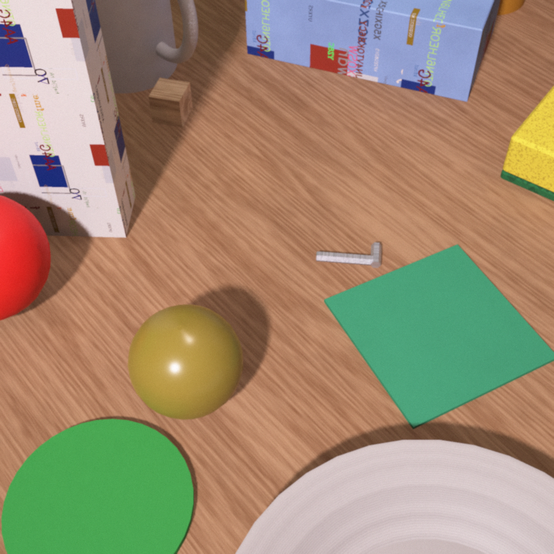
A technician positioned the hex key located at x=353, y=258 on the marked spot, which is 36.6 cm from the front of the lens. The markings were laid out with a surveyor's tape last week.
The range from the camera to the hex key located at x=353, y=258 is 36.6 cm.
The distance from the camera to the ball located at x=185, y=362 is 28.6 cm.
